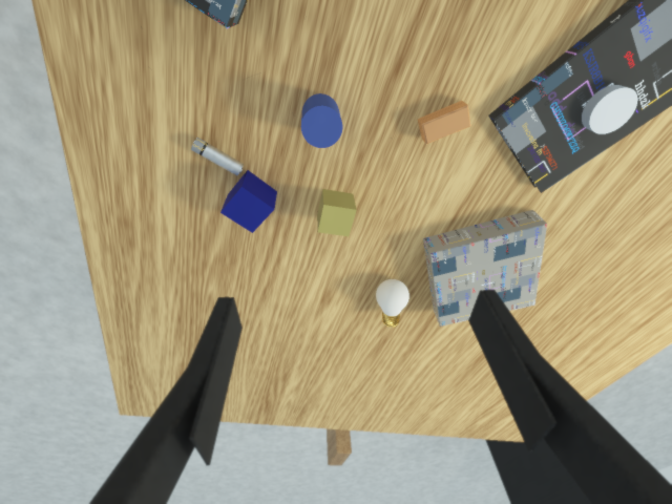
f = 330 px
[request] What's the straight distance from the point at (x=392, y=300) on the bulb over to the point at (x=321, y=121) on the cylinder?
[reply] 249 mm
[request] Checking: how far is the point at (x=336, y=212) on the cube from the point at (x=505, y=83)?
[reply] 206 mm
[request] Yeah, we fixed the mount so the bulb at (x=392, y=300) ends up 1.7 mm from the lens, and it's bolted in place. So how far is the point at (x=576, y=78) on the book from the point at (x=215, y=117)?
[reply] 342 mm
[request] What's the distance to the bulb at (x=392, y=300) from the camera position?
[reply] I think there's been a mix-up: it looks like 434 mm, not 1.7 mm.
